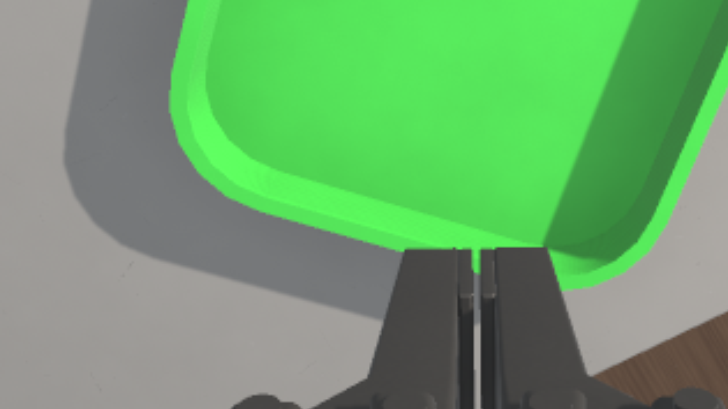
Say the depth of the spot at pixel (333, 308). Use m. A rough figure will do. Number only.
0.46

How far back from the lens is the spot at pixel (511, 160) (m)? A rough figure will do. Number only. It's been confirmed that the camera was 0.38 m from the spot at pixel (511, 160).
0.38

